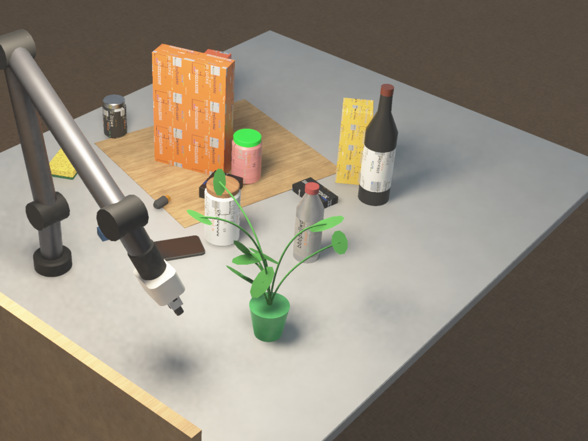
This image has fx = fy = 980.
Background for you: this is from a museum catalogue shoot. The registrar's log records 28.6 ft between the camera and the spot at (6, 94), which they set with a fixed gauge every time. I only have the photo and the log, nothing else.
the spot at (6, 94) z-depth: 28.6 ft
